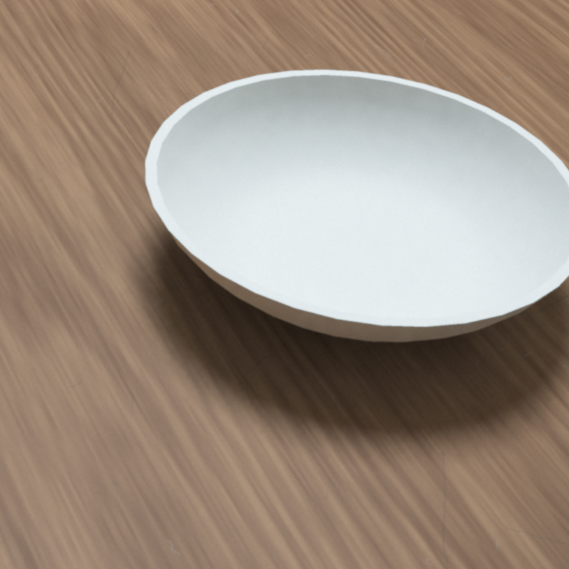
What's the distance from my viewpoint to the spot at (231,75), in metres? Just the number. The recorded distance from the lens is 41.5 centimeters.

0.415

